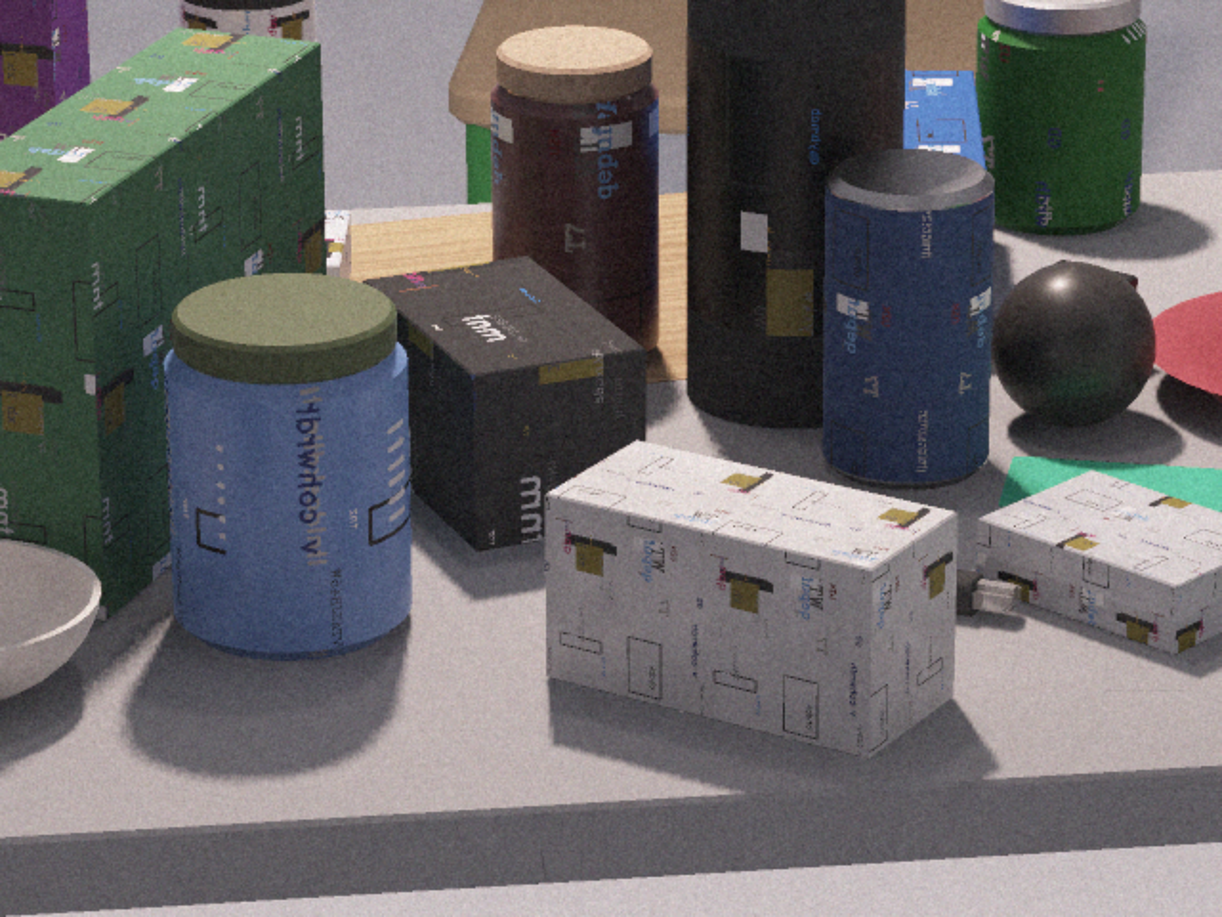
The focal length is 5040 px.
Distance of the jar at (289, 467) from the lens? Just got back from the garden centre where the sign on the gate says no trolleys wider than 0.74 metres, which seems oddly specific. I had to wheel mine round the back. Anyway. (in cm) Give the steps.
True span ≈ 8.7 cm
Edges: (168, 469), (409, 464)
Span in the image = sqrt((409 - 168)^2 + (469 - 464)^2) = 241 px
Depth = focal length * true span / span in the image = 5040 * 8.7 / 241 = 181.9 cm
